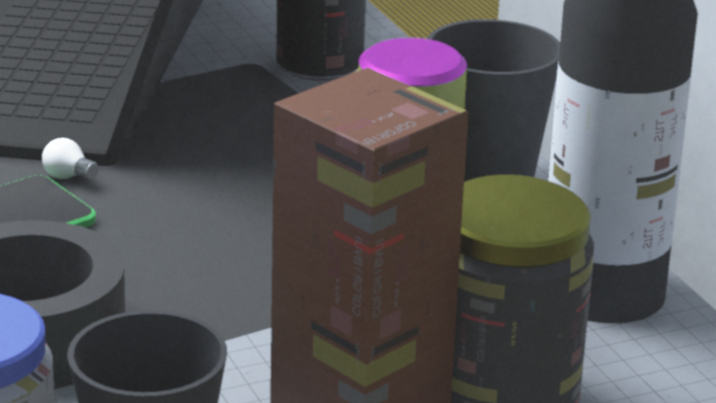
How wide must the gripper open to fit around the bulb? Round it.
I'd estimate 3 cm.
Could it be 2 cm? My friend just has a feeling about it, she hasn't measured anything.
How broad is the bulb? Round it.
I'd estimate 3 cm.
